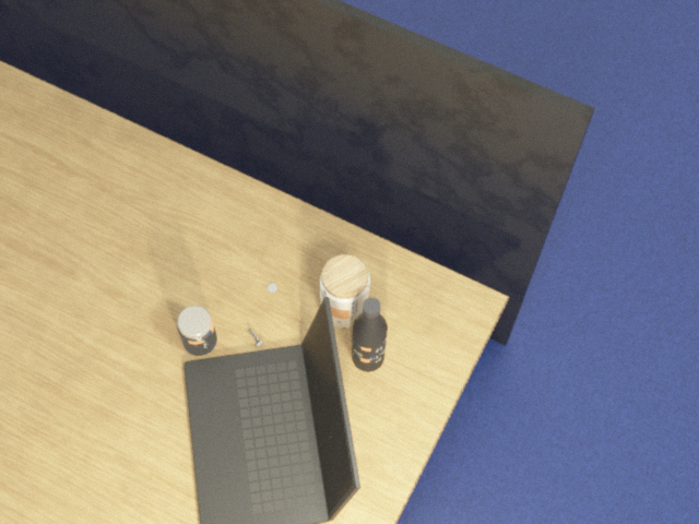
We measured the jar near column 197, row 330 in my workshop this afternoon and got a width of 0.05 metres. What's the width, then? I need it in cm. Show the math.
True size: about 5.0 cm (your figure)
Answer: 5.0 cm
